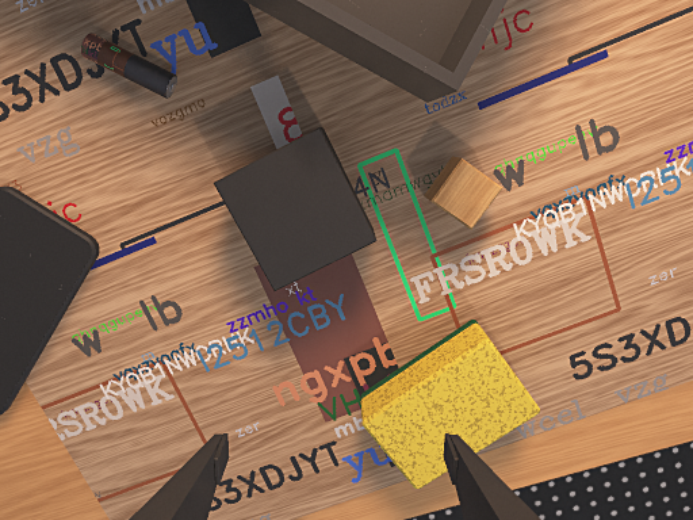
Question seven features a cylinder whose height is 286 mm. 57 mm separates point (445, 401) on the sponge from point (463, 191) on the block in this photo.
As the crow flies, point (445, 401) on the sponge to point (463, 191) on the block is 57 mm.
